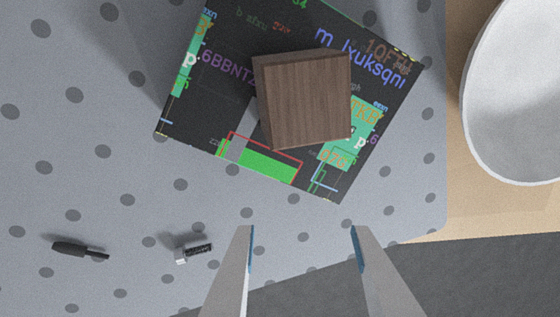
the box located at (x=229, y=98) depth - 0.19 metres
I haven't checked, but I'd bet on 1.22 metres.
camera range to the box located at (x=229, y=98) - 0.19 metres
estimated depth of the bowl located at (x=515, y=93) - 0.27 metres
